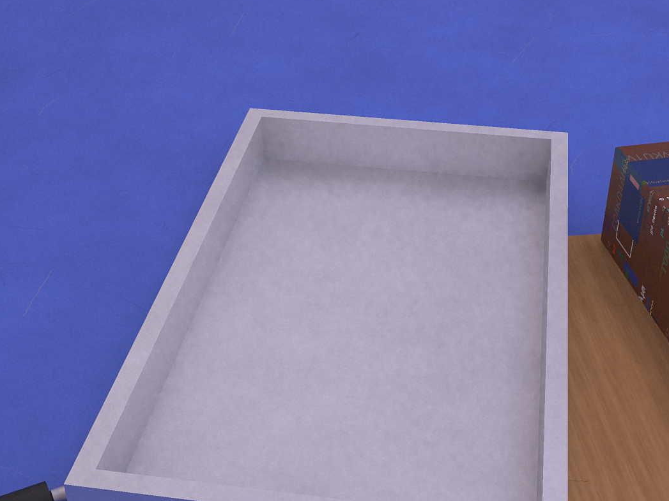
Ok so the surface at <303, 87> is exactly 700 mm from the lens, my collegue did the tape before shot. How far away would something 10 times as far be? 7000 mm
